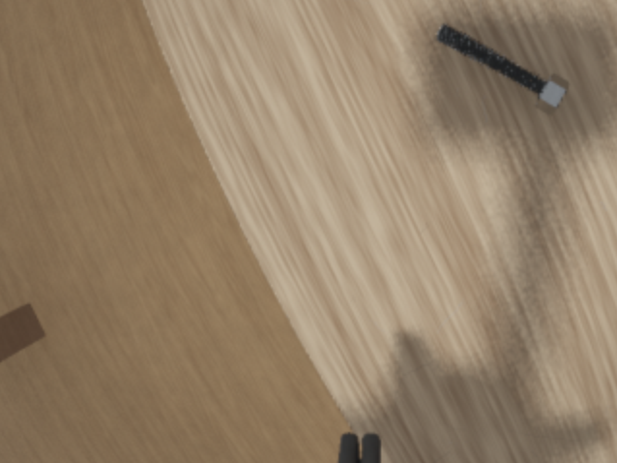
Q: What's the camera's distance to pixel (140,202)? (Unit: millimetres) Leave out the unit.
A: 1309
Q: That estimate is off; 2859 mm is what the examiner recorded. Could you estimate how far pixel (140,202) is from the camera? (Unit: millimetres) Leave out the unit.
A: 2859
